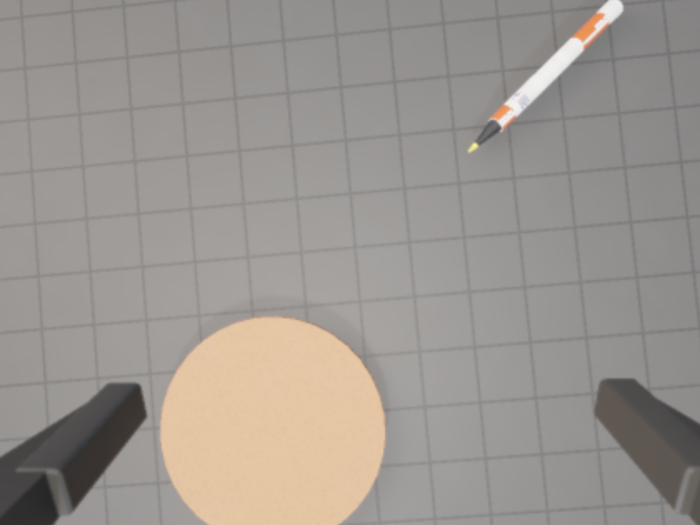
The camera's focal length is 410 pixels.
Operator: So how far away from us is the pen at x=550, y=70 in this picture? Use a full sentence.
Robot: The pen at x=550, y=70 is at a depth of 18 cm.
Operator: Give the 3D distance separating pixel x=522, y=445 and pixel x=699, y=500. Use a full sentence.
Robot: As the crow flies, pixel x=522, y=445 to pixel x=699, y=500 is 12.2 cm.
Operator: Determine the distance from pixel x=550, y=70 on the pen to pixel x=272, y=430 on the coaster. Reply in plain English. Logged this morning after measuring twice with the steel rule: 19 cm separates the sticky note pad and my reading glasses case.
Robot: Straight-line distance, pixel x=550, y=70 on the pen to pixel x=272, y=430 on the coaster: 20.4 cm.
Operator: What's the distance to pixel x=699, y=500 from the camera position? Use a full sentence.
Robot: The range from the camera to pixel x=699, y=500 is 6.8 cm.
